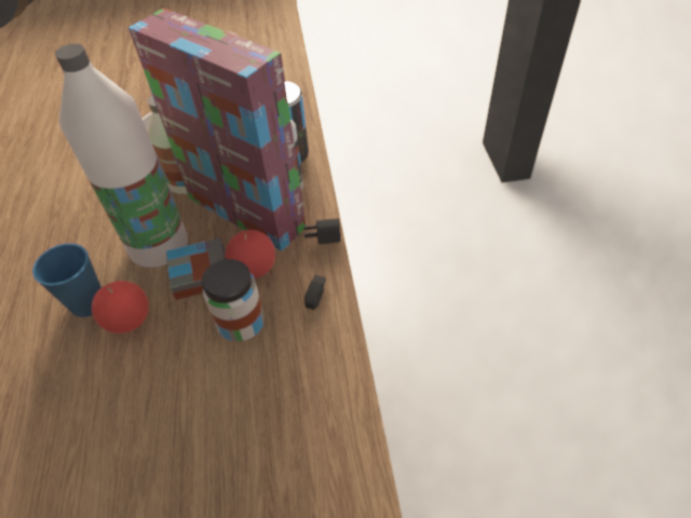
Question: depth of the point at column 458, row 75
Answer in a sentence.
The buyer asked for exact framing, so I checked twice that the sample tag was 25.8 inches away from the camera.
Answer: The distance from the camera to the point at column 458, row 75 is 101 inches.

